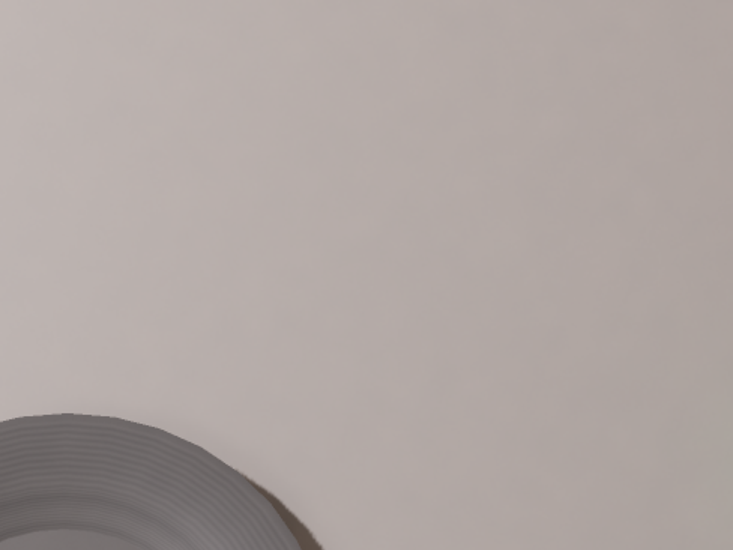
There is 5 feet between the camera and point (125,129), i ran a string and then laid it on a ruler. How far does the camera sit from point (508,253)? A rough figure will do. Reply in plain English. 5 feet from the camera.
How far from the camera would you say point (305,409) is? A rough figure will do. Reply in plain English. The camera is 5 feet from point (305,409).
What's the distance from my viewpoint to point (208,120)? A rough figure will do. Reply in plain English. The depth is 5 feet.
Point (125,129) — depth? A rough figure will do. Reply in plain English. 5 feet, as you mentioned.
